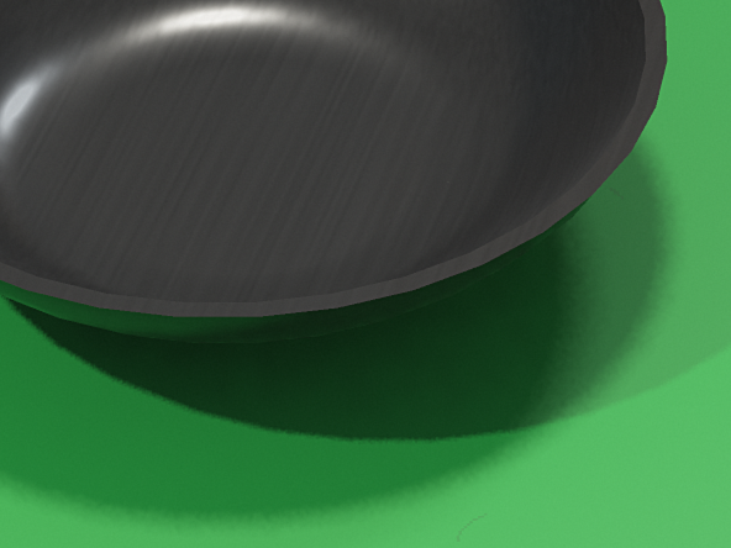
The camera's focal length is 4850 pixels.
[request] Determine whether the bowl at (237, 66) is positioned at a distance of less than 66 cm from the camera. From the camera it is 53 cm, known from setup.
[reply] Yes.
